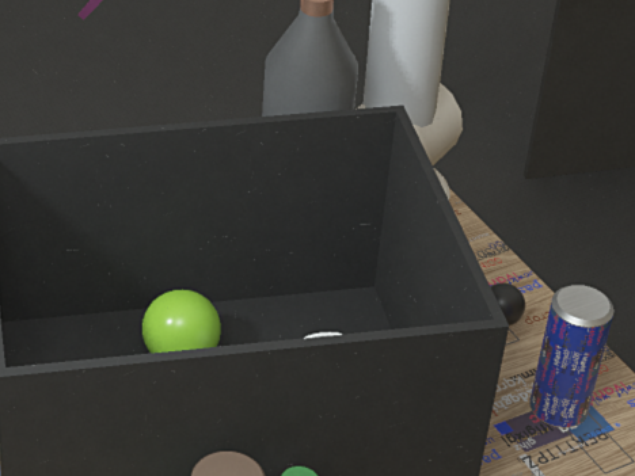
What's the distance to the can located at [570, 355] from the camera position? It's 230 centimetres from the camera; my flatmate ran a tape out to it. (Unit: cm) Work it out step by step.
Depth ≈ 230.0 cm, as given
There's nothing to calculate: the depth is 230.0 cm.
